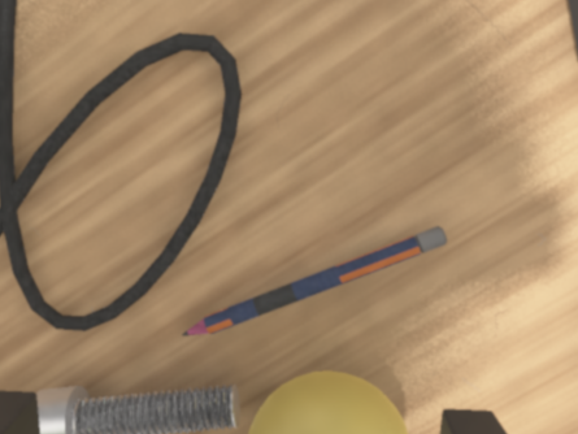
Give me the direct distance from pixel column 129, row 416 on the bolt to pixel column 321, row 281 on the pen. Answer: About 82 mm.
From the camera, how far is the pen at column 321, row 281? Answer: Roughly 200 mm from the viewpoint.
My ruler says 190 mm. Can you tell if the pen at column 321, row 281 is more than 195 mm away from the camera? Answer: no
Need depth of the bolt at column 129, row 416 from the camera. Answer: It's 190 mm away.
